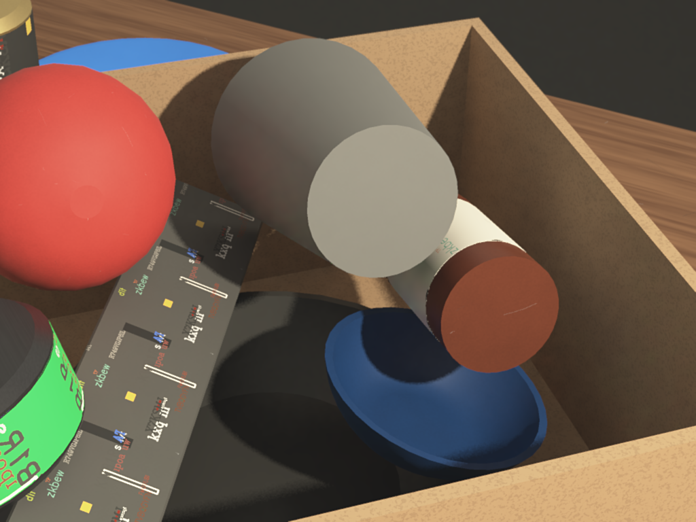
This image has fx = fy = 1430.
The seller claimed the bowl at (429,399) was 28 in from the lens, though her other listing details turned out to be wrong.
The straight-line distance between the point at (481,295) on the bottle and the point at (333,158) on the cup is 2.9 in.
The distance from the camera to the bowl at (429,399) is 21.5 in.
